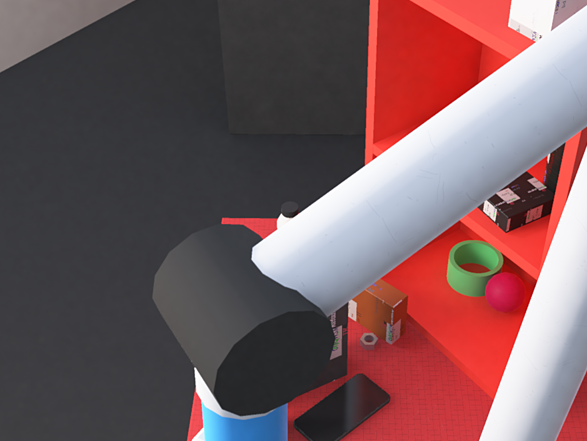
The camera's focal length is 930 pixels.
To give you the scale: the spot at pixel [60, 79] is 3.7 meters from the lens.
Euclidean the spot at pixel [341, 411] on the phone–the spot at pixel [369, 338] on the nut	0.16 meters
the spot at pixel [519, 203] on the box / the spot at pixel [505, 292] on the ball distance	0.28 meters
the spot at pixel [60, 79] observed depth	3.7 meters
